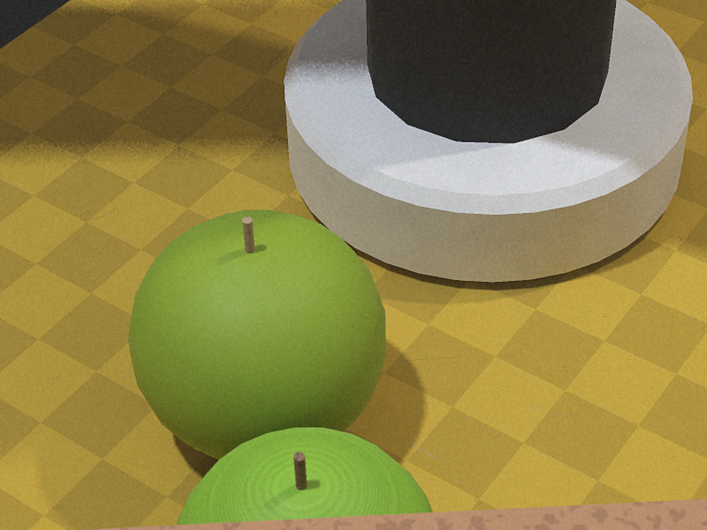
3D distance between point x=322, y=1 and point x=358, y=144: 13 centimeters.
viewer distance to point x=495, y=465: 41 centimeters.
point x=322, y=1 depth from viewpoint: 57 centimeters.
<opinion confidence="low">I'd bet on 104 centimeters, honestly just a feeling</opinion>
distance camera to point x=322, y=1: 57 centimeters.
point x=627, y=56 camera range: 48 centimeters.
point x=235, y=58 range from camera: 54 centimeters.
